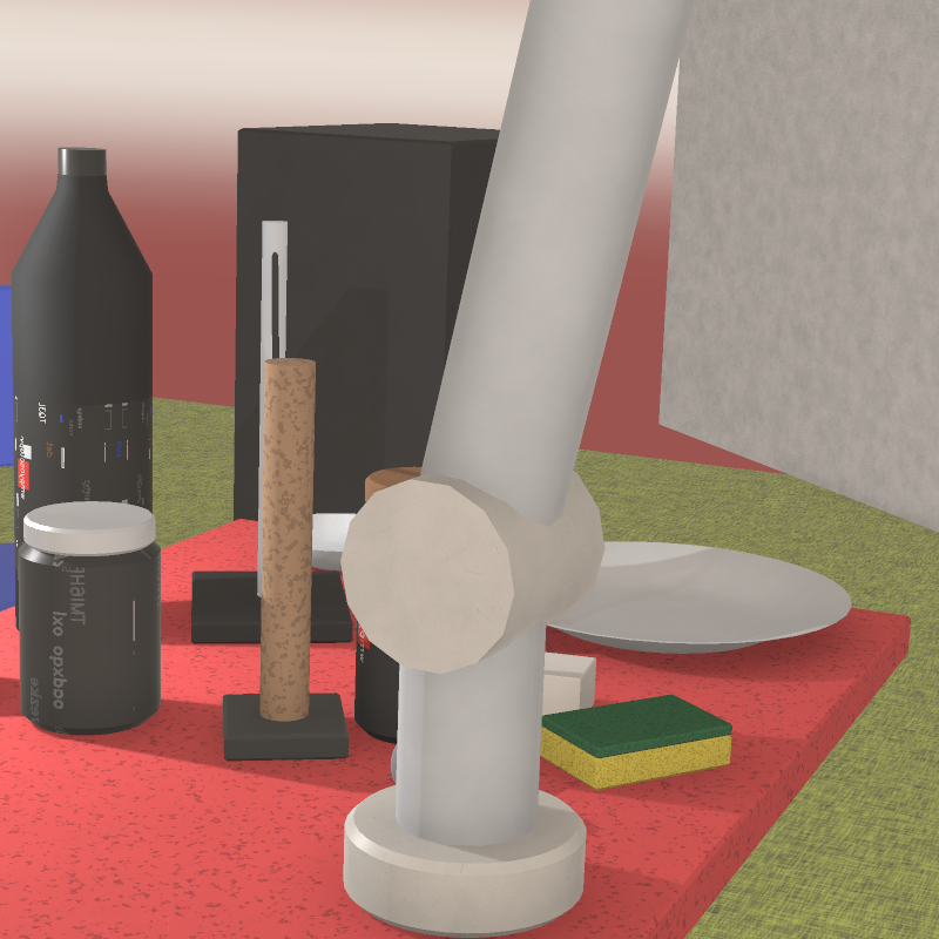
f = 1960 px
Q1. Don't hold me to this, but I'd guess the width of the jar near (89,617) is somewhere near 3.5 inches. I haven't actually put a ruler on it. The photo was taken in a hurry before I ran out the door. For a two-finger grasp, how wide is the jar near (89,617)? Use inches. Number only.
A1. 3

